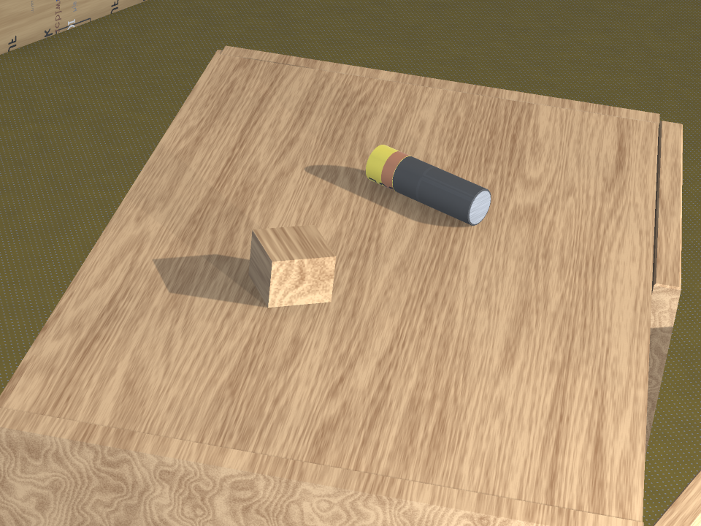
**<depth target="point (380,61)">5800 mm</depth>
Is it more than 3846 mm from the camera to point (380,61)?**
yes

